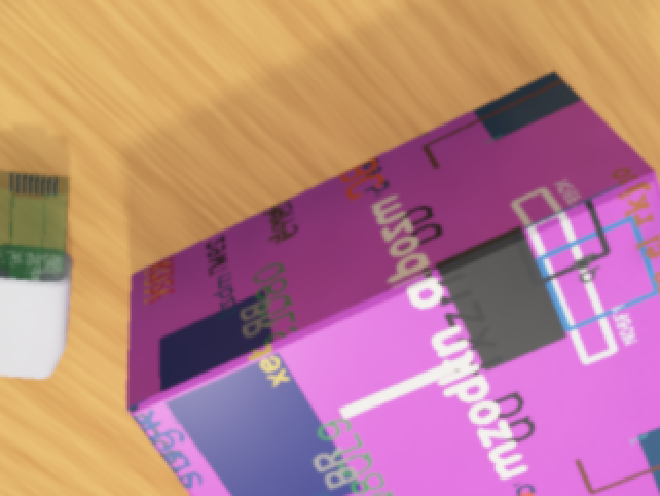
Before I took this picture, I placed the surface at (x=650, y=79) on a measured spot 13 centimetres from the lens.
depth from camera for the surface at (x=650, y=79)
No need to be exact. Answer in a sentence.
Seen from the camera, the surface at (x=650, y=79) lies at a depth of 13 centimetres.
